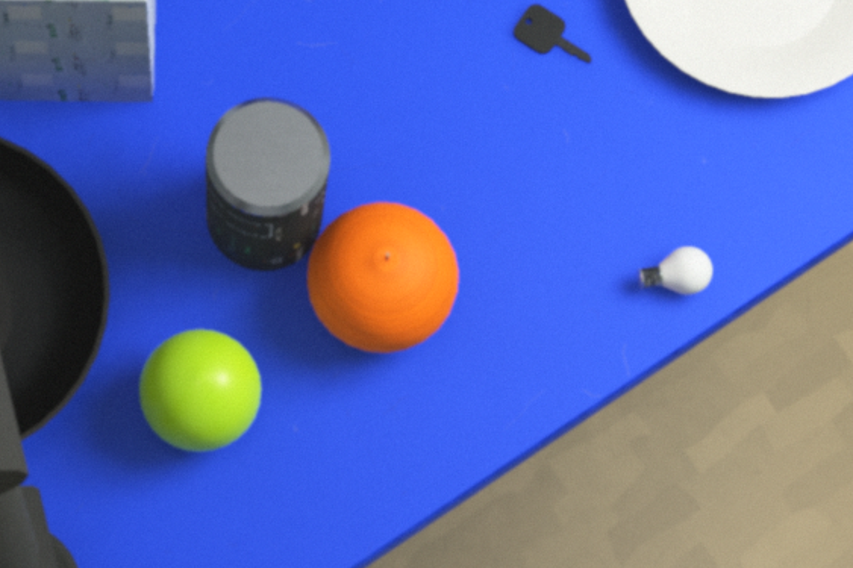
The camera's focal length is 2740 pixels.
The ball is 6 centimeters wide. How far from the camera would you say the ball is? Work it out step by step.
True size = 6.0 cm (your figure)
Opposite edges: (140, 390), (259, 390)
Size in pixels = 259 − 140 = 119 px
Distance from the camera = focal length × true size / size in pixels = 2740 × 6.0 / 119 = 138.2 cm
